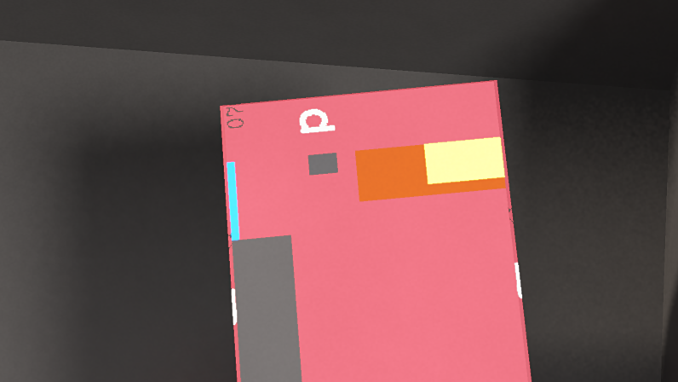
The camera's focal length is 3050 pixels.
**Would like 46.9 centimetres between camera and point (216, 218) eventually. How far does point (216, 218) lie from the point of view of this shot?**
Approx. 81.7 centimetres.

